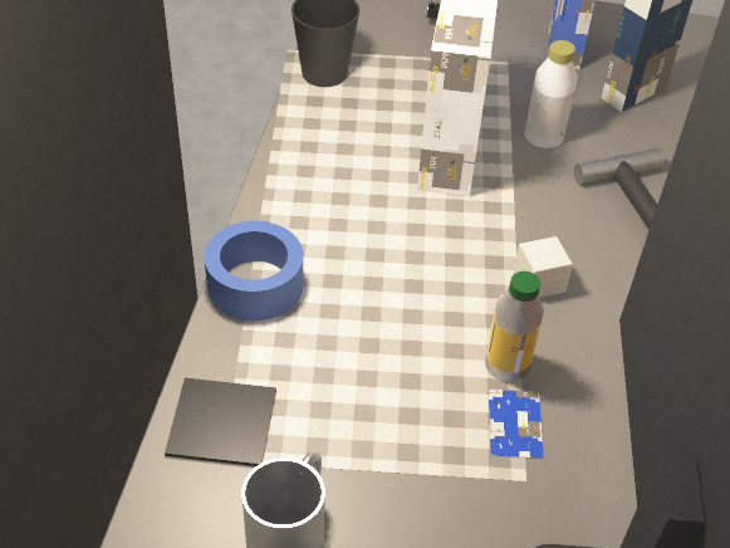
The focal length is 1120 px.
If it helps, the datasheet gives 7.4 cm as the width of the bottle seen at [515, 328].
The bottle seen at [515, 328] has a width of 7.4 cm.
